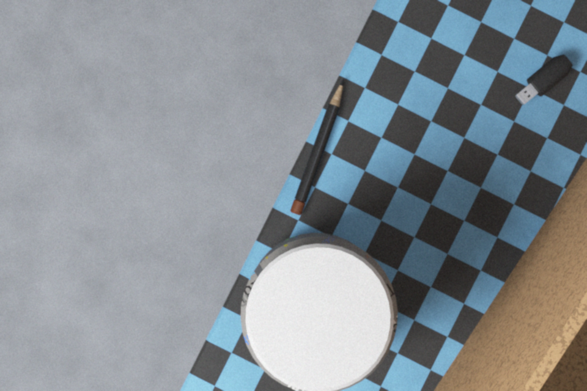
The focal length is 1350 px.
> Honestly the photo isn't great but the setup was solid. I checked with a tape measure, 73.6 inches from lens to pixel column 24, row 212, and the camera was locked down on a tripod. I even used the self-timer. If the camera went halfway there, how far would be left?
36.8 inches.
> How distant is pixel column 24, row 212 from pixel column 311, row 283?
Approx. 42.2 inches.
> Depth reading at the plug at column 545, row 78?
Approx. 39.9 inches.
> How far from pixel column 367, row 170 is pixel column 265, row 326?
Approx. 8 inches.
